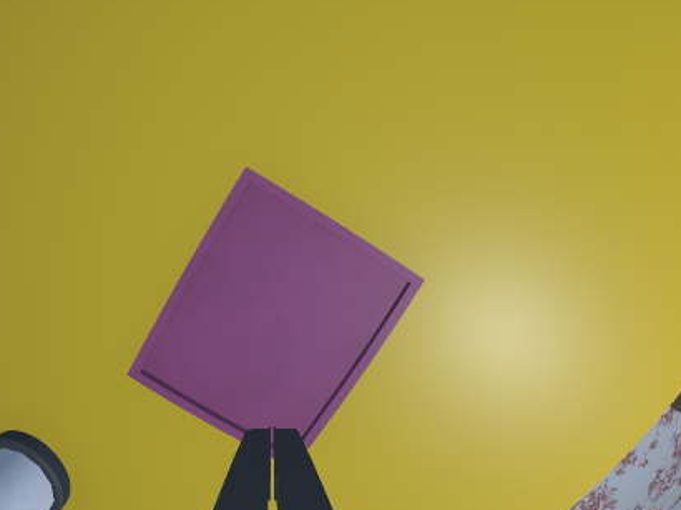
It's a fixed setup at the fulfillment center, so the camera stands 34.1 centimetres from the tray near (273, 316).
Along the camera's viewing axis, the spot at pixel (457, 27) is 34.2 centimetres out.
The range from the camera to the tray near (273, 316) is 34.1 centimetres.
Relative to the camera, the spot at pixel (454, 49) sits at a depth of 34.4 centimetres.
